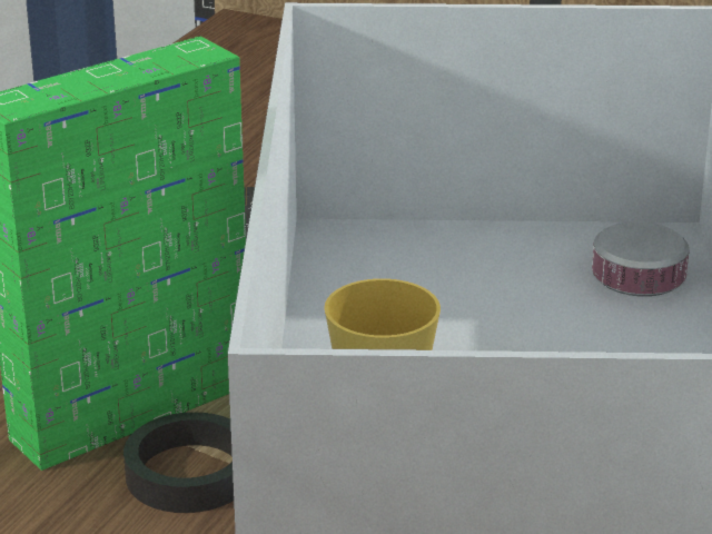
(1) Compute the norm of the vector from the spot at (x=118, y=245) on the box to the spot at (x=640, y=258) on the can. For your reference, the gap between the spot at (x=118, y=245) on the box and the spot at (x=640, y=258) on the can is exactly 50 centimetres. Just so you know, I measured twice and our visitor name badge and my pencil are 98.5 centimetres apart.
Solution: 50 centimetres.
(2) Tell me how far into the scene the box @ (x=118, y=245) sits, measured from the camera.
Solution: About 133.5 centimetres.
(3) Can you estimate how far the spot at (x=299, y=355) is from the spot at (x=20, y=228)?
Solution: About 27.7 centimetres.
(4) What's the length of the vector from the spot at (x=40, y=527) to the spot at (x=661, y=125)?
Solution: About 71 centimetres.
